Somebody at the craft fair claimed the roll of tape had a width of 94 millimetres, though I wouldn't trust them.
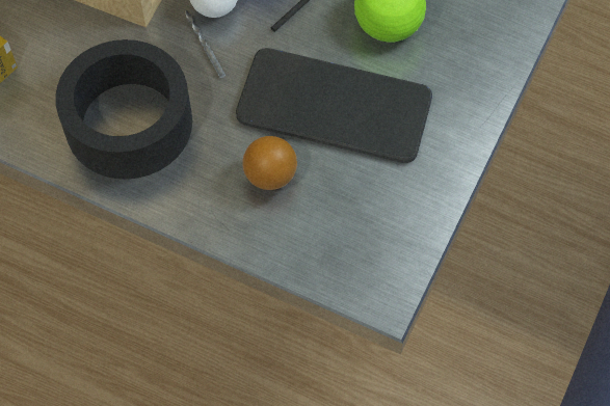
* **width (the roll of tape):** 101 millimetres
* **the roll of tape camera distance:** 1107 millimetres
